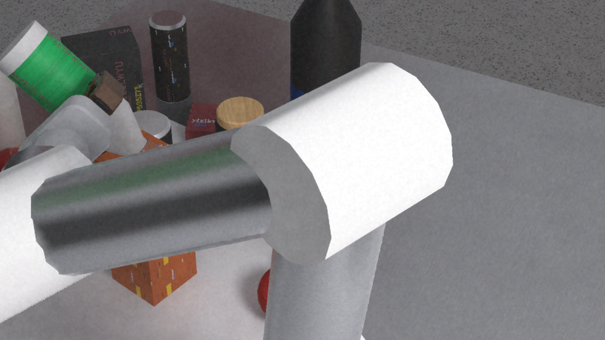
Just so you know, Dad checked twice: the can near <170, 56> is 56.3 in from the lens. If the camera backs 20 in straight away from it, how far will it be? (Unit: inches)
76.3 in
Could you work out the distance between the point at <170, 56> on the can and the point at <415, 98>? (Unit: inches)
33.1 in
